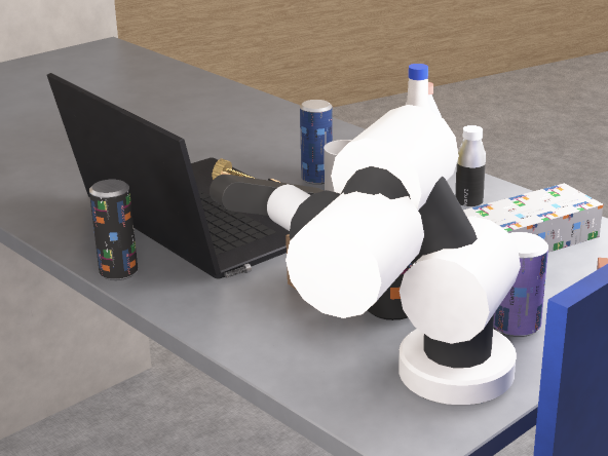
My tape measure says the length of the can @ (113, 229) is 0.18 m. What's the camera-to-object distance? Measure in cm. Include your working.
Physical size = 18.0 cm (as stated)
Opposite edges: (108, 179), (119, 279)
Size in pixels = sqrt((119 - 108)^2 + (279 - 179)^2) = 101 px
Focal length ≈ 1080 px
Distance = focal length * physical size / size in pixels = 1080 * 18.0 / 101 = 192.5 cm
